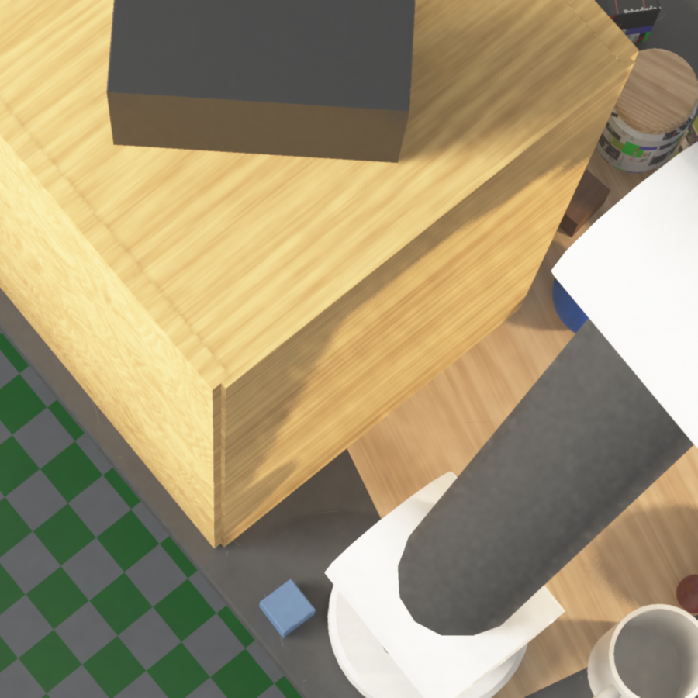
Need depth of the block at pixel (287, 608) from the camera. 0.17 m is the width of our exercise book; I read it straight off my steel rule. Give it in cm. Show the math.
Actual span ~ 2.9 cm
Endpoints: (270, 620), (303, 595)
Span in pixels = sqrt((303 - 270)**2 + (620 - 595)**2) = 41 px
Focal length ~ 2660 px
Depth = focal length * actual span / span in pixels = 2660 * 2.9 / 41 = 188.1 cm
